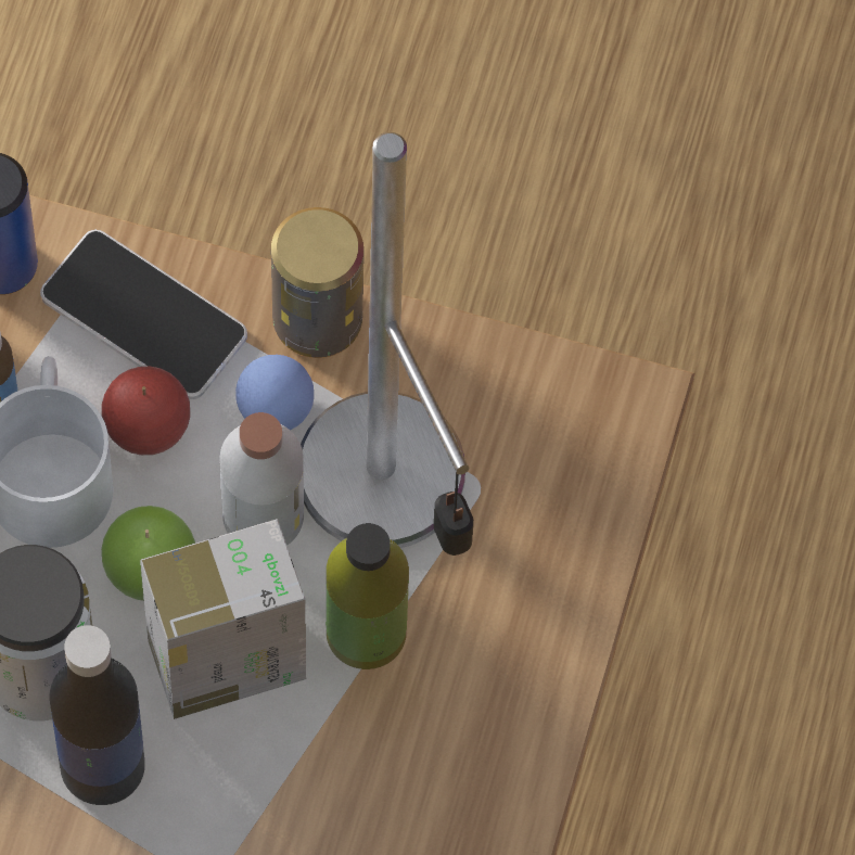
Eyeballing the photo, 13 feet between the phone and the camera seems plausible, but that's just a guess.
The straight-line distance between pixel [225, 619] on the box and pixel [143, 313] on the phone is 1 foot.
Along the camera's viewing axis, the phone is 11 feet out.
